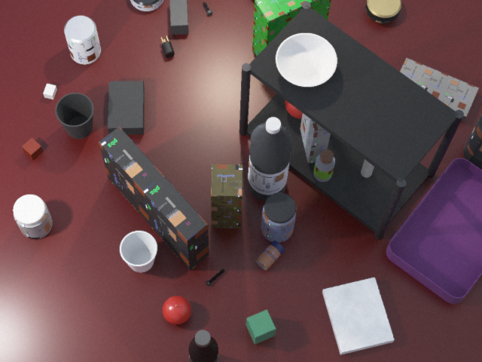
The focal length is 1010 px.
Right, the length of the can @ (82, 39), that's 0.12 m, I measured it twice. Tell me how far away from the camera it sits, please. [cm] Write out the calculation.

Physical size ≈ 12.0 cm (your figure)
Endpoints: (77, 16), (88, 64)
Size in pixels = √((88 - 77)² + (64 - 16)²) = 49 px
Depth = focal length × physical size / size in pixels = 1010 × 12.0 / 49 = 247.3 cm
